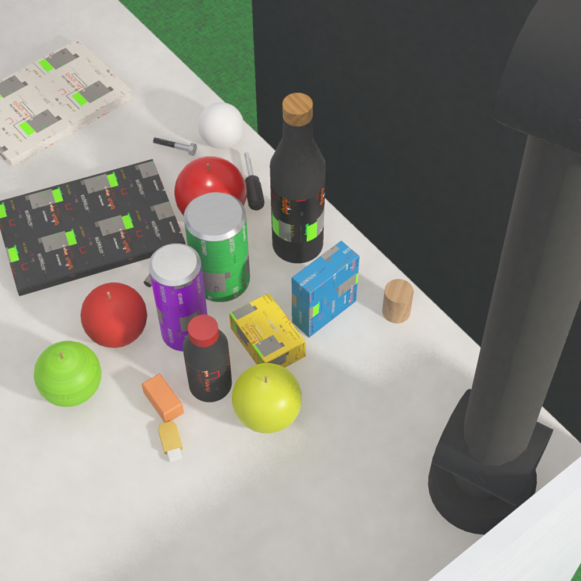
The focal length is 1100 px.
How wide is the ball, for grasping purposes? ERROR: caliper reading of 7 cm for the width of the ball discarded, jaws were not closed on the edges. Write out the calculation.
Depth: about 134.4 cm
Opposite edges: (204, 109), (236, 141)
Apparent size = sqrt((236 - 204)^2 + (141 - 109)^2) = 45 px
Physical size = depth * apparent size / focal length = 134.4 * 45 / 1100 = 5.5 cm
